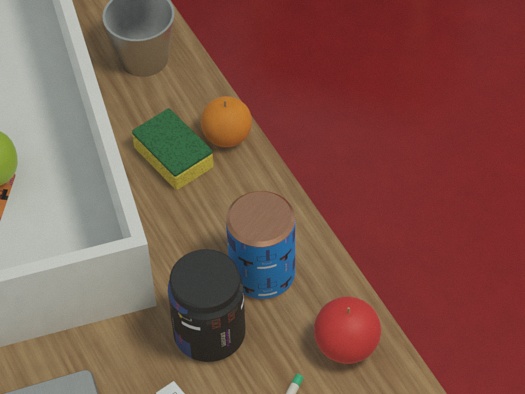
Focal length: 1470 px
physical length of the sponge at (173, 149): 0.1 m
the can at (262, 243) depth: 1.5 m
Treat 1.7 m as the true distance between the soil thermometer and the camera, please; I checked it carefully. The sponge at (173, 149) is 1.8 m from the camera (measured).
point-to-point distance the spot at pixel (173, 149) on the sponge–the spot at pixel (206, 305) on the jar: 0.3 m
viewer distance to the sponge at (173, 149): 1.8 m
